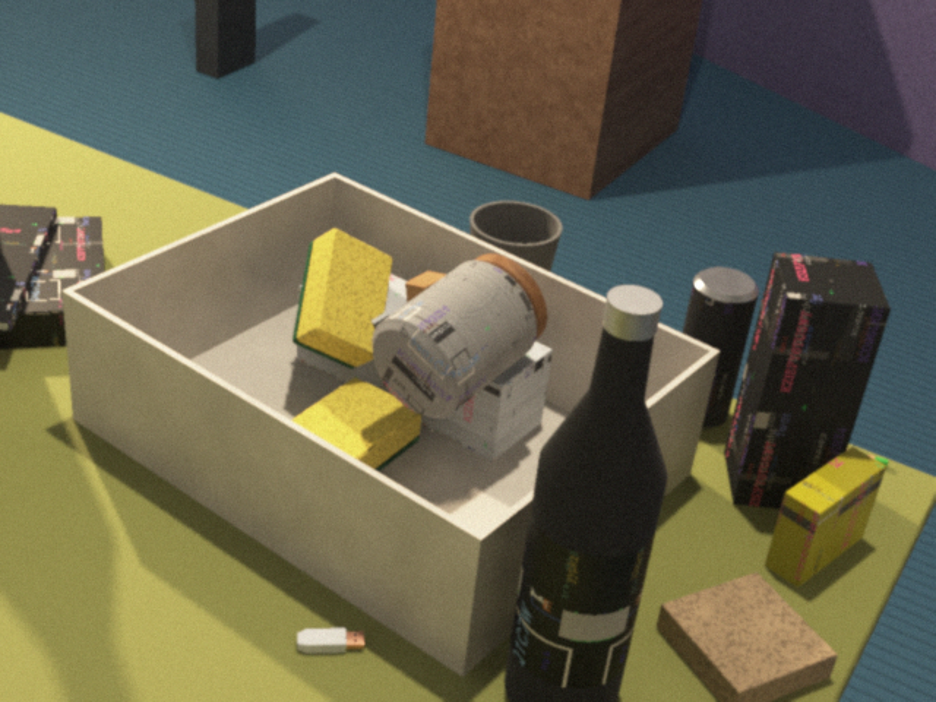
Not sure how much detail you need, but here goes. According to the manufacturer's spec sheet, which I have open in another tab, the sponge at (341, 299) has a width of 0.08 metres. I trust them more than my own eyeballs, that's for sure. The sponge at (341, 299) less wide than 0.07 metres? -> no
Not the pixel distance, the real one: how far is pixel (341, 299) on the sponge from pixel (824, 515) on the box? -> 0.47 metres
